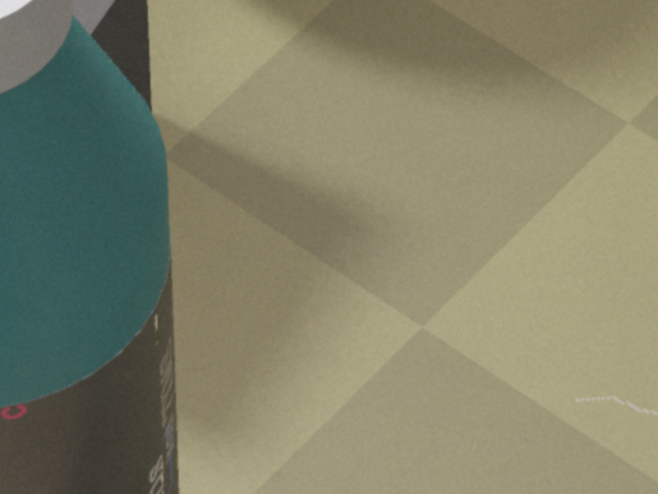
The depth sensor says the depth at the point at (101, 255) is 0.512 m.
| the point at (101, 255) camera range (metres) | 0.512 |
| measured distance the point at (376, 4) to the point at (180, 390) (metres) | 0.083 |
